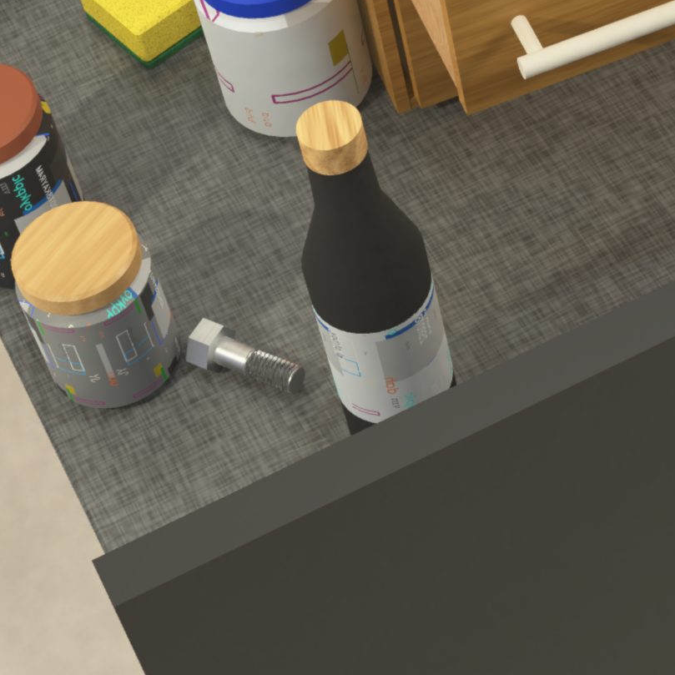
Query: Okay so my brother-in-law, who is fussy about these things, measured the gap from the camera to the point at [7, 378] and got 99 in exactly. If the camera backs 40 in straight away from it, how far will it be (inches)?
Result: 139
